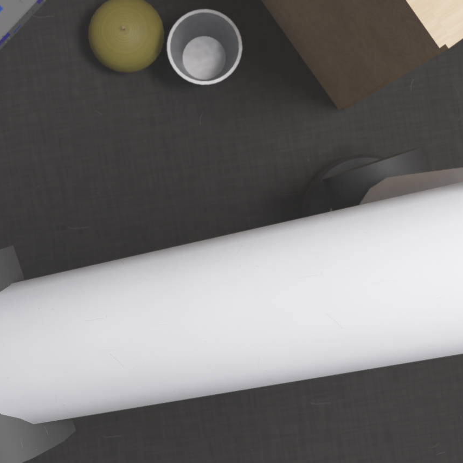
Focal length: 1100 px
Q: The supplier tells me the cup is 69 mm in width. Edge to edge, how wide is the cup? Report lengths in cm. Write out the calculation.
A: True span ≈ 6.9 cm (as stated)
No estimate is needed, so the answer is 6.9 cm.
